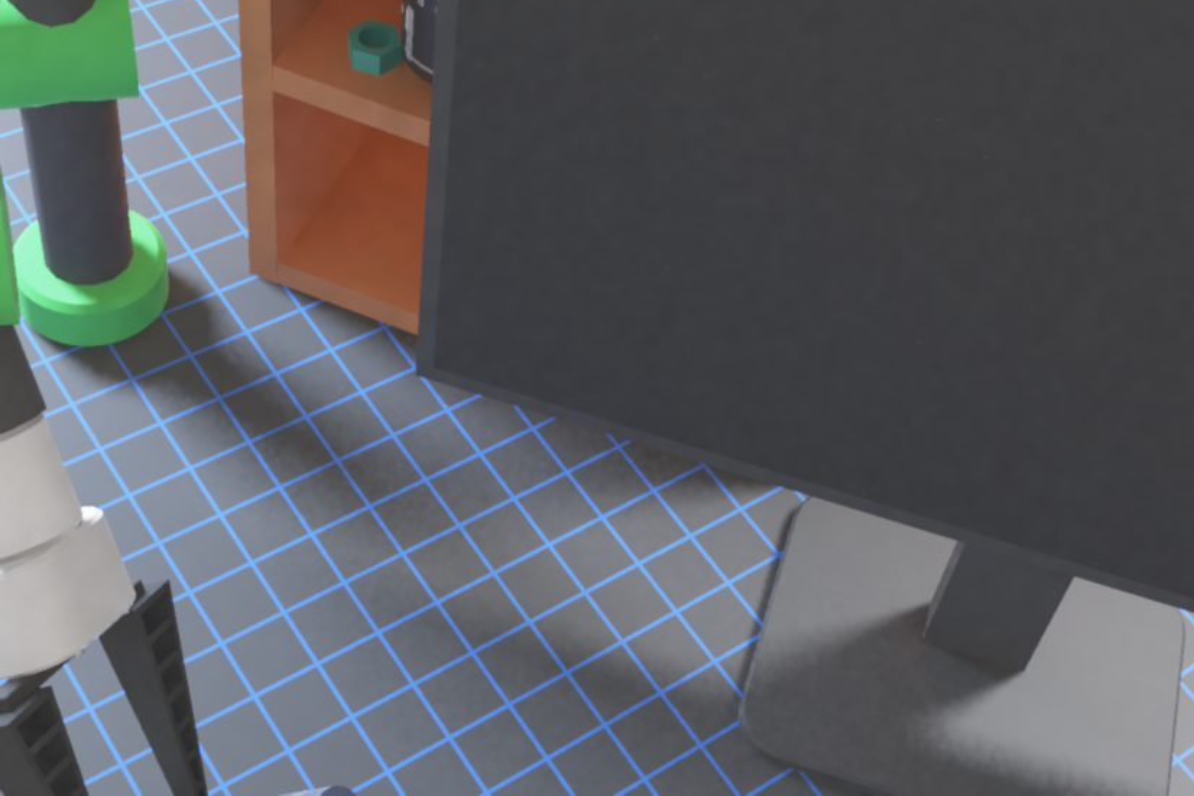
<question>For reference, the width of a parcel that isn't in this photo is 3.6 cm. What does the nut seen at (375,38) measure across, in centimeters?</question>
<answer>2.7 cm</answer>
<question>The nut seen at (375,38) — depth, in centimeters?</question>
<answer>101.1 cm</answer>
